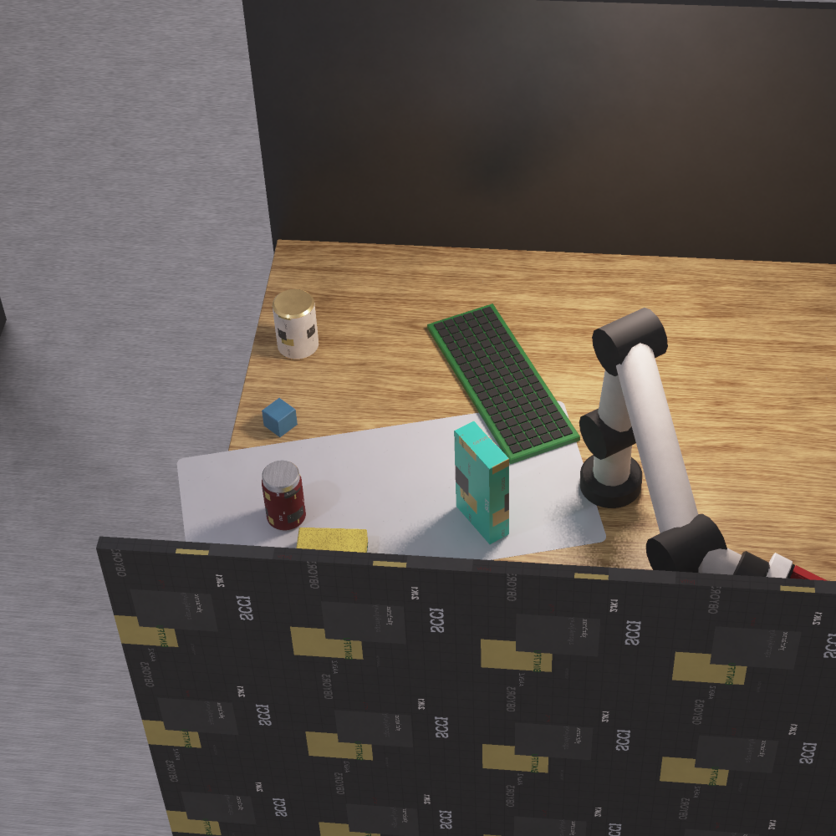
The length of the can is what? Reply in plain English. Roughly 0.13 meters.
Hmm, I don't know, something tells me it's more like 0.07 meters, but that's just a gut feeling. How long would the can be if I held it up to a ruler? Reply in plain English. Approximately 0.13 meters.
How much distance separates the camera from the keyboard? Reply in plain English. It's 3.11 meters away.
